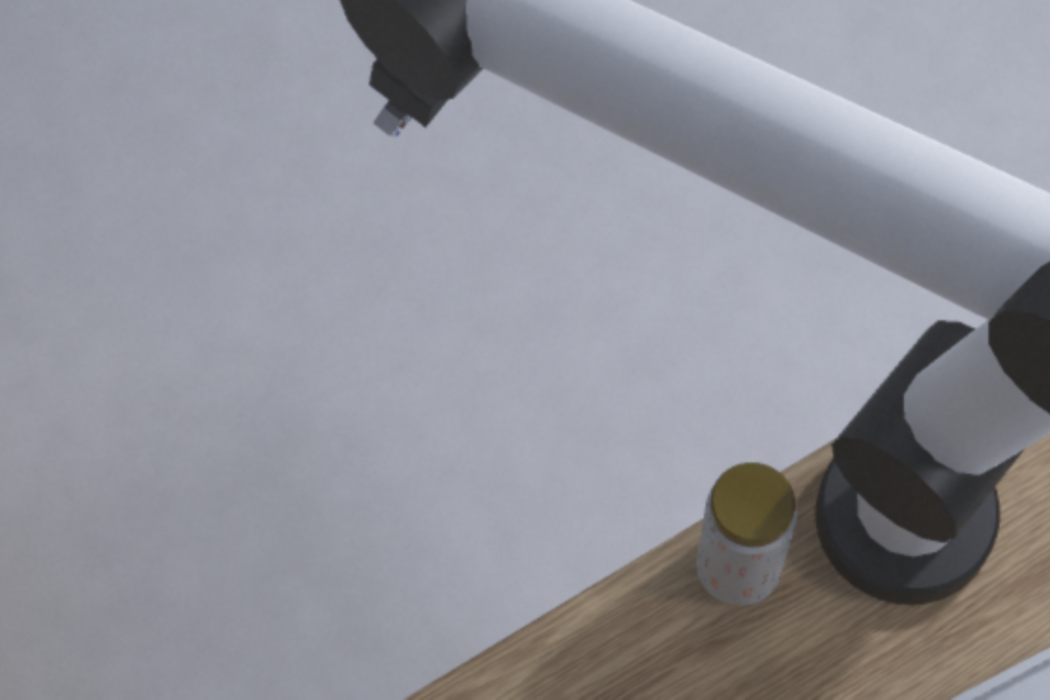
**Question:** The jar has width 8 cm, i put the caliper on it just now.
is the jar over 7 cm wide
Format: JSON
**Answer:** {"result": true}

